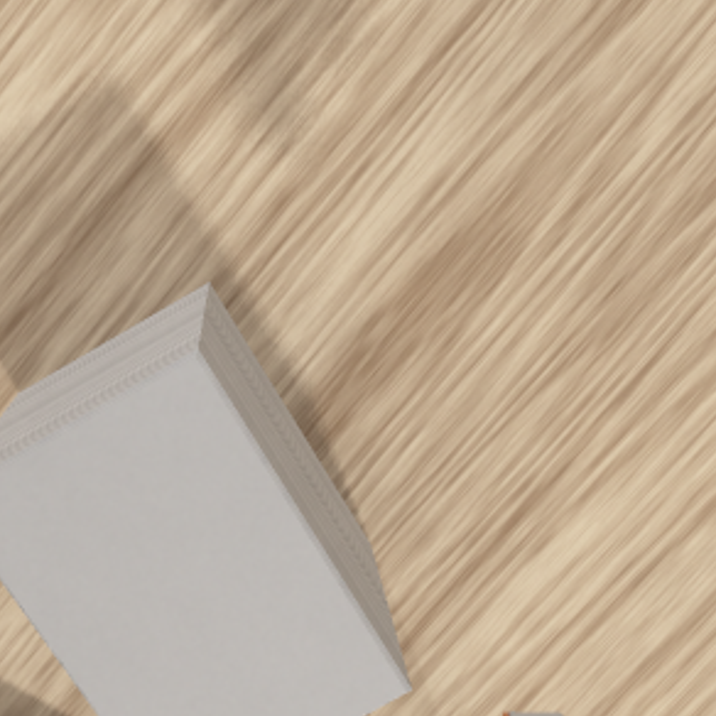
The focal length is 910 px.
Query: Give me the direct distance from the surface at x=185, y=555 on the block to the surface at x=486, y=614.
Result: Around 101 mm.
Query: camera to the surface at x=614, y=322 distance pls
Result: About 218 mm.
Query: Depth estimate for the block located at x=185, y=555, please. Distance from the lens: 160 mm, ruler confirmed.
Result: 160 mm from the camera.
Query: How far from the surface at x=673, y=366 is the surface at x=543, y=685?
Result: 87 mm
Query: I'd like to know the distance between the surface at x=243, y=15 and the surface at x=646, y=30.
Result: It comes to 88 mm.
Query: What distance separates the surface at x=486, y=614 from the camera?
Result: The camera is 236 mm from the surface at x=486, y=614.
